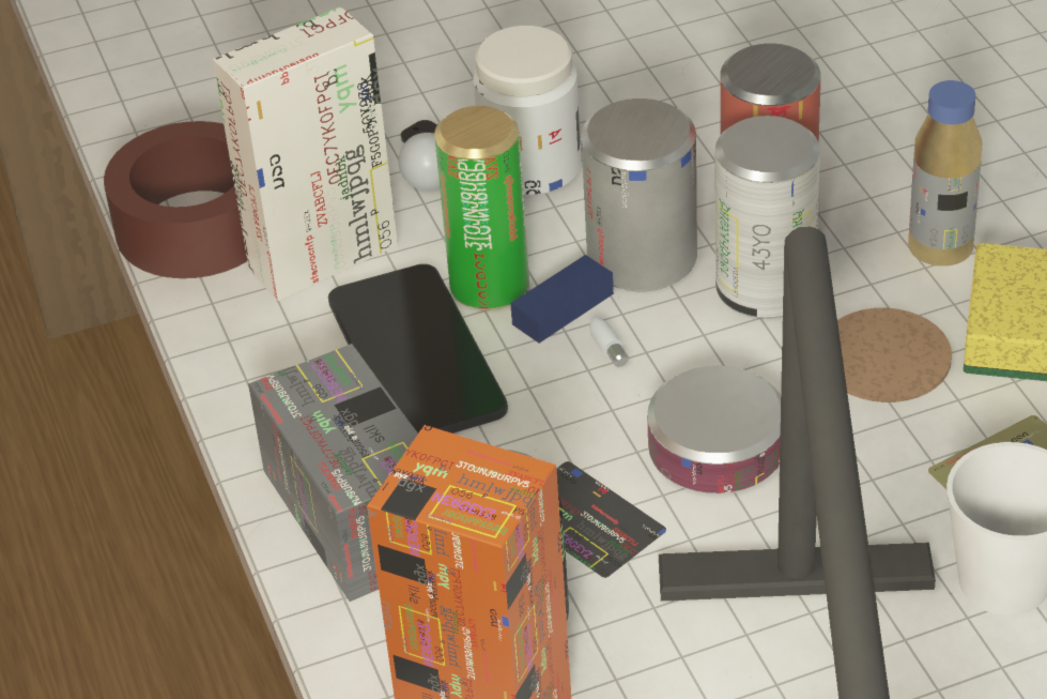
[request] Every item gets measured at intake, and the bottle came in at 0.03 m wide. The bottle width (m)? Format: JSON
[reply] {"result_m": 0.03}
